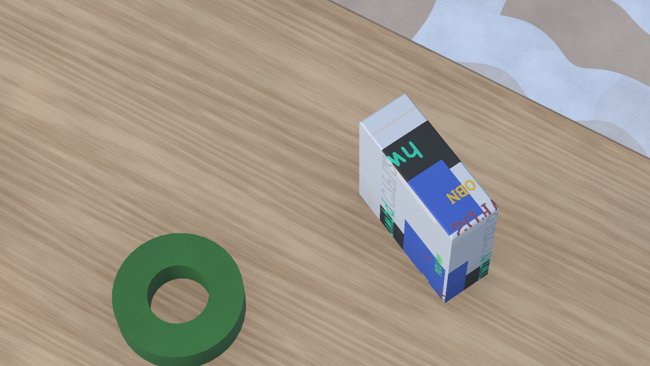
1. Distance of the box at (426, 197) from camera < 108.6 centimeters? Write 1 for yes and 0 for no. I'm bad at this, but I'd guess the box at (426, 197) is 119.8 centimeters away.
1
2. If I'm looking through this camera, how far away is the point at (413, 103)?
92.3 centimeters
